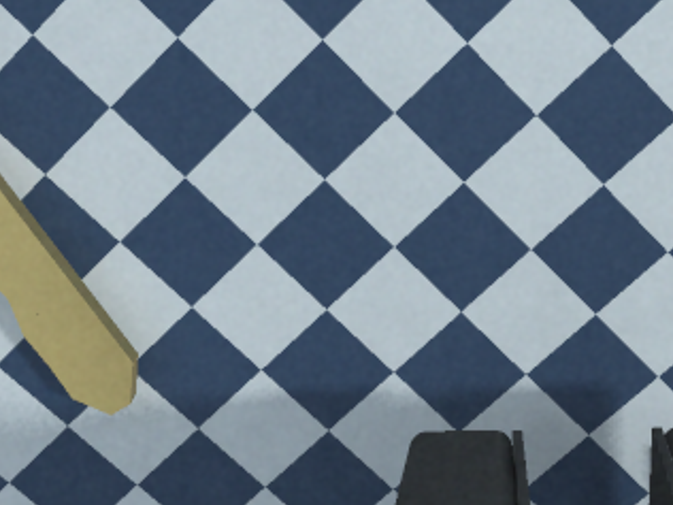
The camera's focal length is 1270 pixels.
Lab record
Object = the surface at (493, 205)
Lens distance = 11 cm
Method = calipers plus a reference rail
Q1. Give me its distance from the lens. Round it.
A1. The range from the camera to the surface at (493, 205) is 11 cm.

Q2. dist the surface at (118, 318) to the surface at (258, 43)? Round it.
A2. The 3D distance between the surface at (118, 318) and the surface at (258, 43) comes to 3 cm.

